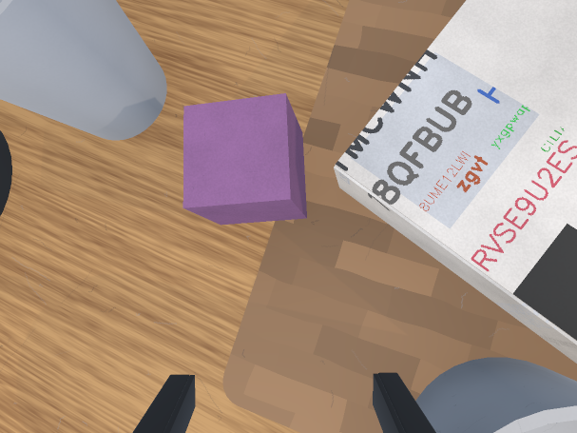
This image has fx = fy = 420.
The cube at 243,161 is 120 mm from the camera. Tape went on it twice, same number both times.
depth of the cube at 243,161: 120 mm
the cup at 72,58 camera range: 113 mm
